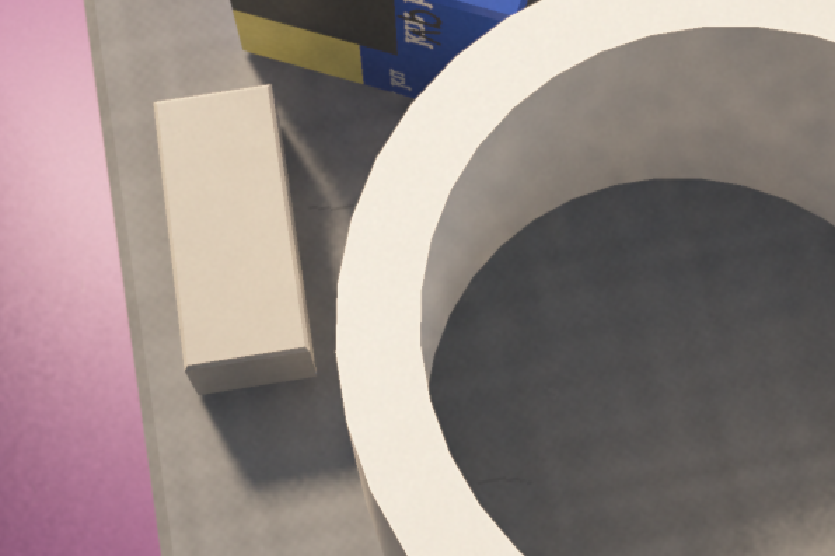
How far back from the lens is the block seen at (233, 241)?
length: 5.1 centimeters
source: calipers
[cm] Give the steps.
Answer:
True size = 5.1 cm (from the question)
Edge pixels: (210, 94), (252, 385)
Size in pixels = sqrt((252 - 210)^2 + (385 - 94)^2) = 294 px
Focal length ≈ 1600 px
Distance from the camera = focal length * true size / size in pixels = 1600 * 5.1 / 294 = 27.8 cm
